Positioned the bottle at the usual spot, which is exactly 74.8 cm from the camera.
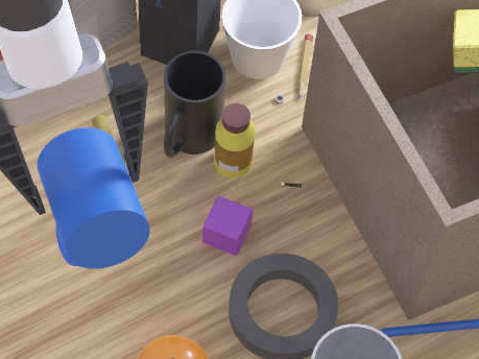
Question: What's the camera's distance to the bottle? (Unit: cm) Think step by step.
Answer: Depth ≈ 74.8 cm (as stated)
So the depth is 74.8 cm.
